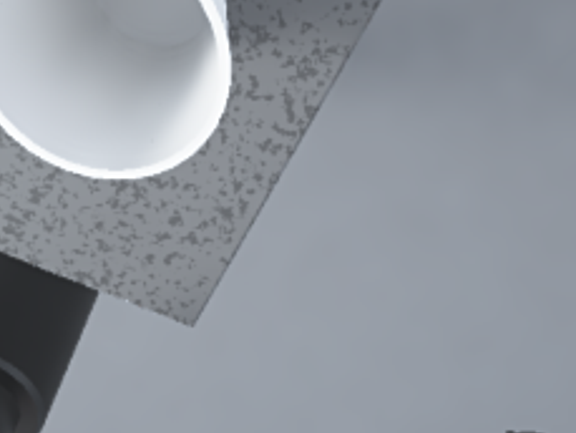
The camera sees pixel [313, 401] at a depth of 1.327 metres.
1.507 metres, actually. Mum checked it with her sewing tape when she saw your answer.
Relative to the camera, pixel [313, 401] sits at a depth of 1.507 metres.
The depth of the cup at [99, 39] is 0.324 metres.
